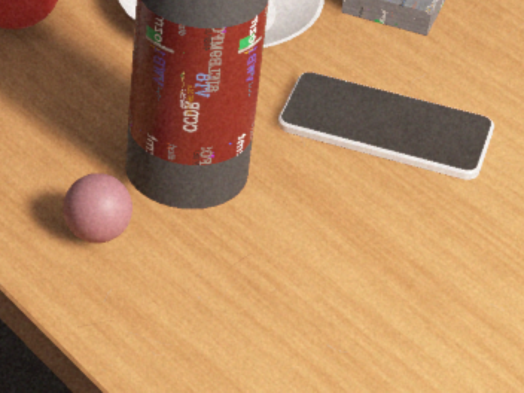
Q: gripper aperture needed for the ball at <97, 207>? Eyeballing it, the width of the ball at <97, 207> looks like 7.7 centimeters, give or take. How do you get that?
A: Depth ≈ 123.7 cm
Endpoints: (73, 184), (121, 232)
Span in pixels = sqrt((121 - 73)^2 + (232 - 184)^2) = 68 px
Focal length ≈ 1850 px
Real span = depth * span in pixels / focal length = 123.7 * 68 / 1850 = 4.5 cm
